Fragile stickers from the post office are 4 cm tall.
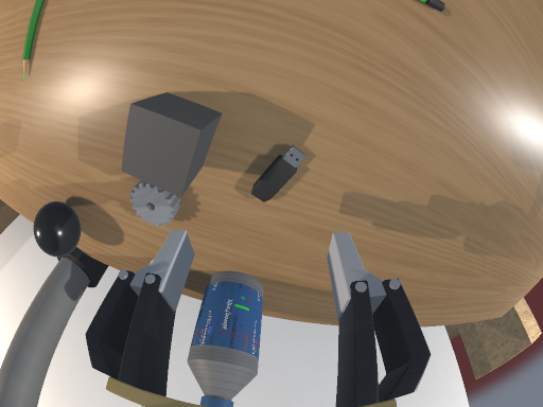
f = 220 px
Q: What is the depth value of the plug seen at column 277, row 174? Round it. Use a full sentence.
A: Relative to the camera, the plug seen at column 277, row 174 sits at a depth of 16 cm.
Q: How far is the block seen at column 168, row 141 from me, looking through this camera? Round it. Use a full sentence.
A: The block seen at column 168, row 141 is at a depth of 11 cm.
